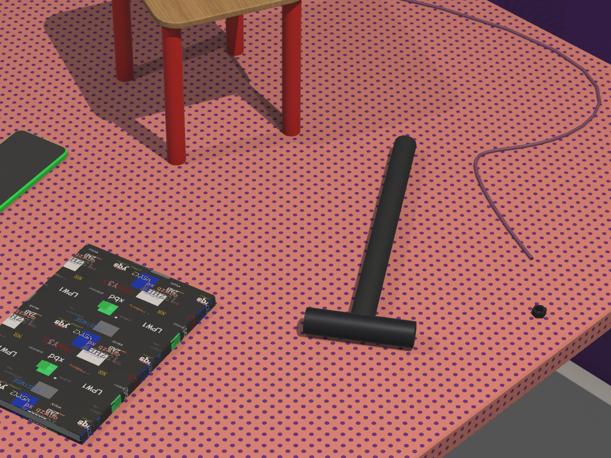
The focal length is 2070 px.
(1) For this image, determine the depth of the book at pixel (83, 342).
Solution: 2 metres.
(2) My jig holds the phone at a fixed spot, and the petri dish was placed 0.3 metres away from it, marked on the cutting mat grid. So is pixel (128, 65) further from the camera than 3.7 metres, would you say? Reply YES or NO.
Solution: NO.
